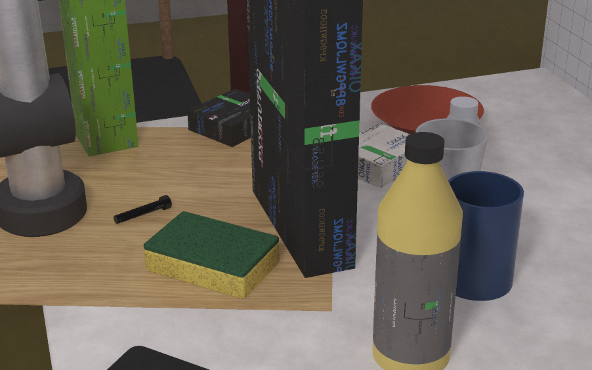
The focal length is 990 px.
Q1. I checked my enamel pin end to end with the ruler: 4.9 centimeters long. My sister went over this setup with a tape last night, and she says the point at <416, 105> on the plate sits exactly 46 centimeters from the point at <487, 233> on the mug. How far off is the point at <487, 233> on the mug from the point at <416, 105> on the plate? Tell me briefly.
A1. 46 centimeters, going by the figure you gave.

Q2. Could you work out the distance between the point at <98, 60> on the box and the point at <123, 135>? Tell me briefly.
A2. 10.9 centimeters

